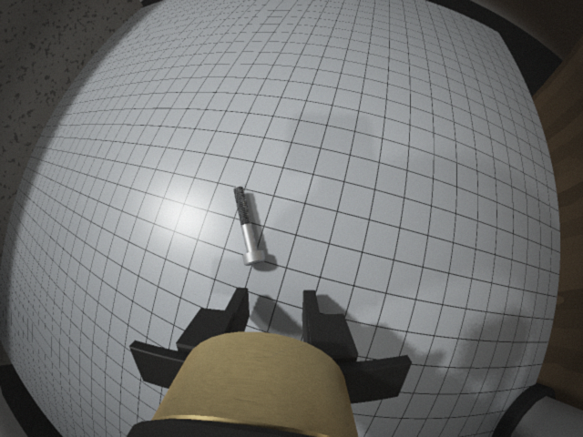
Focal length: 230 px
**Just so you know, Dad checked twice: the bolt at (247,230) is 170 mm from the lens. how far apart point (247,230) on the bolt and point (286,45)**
about 238 mm

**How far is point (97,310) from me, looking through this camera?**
about 177 mm

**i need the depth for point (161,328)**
about 168 mm

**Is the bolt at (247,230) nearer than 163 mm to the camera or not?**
nope

